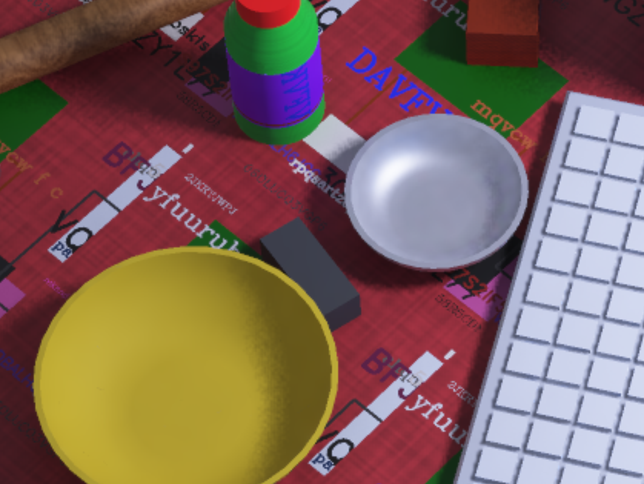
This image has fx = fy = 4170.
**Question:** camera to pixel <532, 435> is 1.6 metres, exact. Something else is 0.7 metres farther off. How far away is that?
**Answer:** 2.3 metres.

